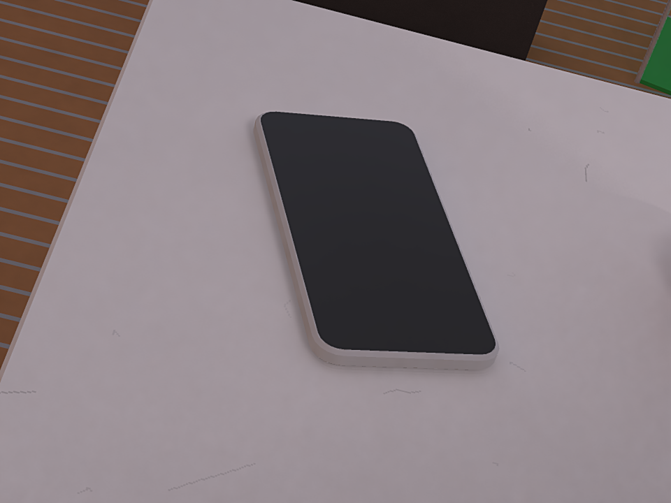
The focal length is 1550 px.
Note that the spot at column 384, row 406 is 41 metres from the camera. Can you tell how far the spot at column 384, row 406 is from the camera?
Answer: It looks closer to 0.587 metres, so I'd double-check that 41 metres.
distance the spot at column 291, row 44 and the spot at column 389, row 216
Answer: 0.147 metres
